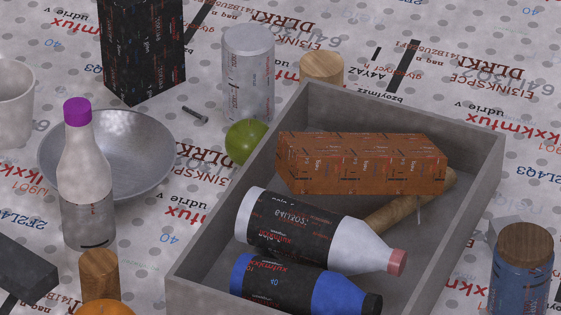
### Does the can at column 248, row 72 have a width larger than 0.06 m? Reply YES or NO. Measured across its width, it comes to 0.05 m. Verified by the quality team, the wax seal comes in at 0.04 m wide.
NO

